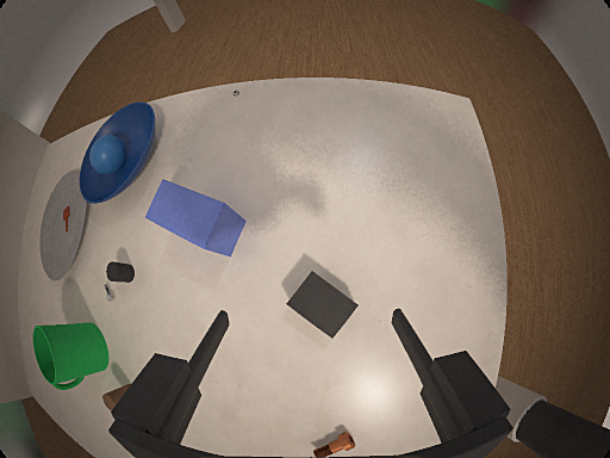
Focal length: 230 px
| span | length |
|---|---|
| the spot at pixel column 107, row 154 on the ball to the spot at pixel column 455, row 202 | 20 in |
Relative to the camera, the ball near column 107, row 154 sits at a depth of 10.1 in.
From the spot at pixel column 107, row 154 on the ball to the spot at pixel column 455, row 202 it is 20 in.
